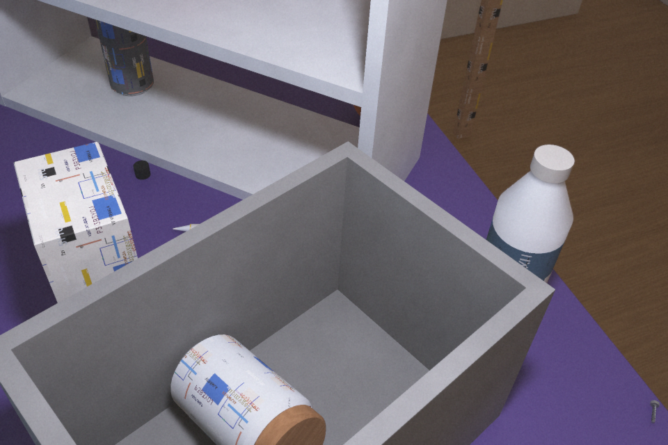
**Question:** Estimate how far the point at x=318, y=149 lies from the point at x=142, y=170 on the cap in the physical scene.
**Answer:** 19.7 cm.

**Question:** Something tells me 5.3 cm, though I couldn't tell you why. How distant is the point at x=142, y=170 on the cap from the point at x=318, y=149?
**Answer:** 19.7 cm.

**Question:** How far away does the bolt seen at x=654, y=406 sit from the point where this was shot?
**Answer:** 57.8 cm.

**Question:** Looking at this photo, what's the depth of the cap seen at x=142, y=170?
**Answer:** 74.3 cm.

